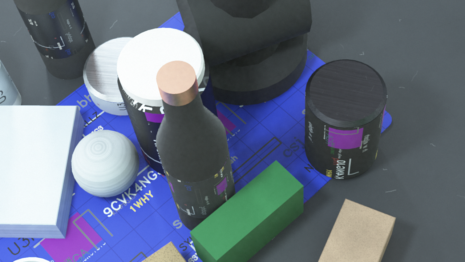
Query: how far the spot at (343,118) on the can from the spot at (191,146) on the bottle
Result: 148 millimetres
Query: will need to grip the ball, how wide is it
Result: 65 millimetres
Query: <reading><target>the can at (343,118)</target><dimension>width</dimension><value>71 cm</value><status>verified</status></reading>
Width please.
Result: About 71 millimetres, going by the photo. Is 71 cm a typo?
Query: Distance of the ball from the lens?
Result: 742 millimetres
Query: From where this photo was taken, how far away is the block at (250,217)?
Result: 707 millimetres
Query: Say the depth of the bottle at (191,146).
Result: 630 millimetres
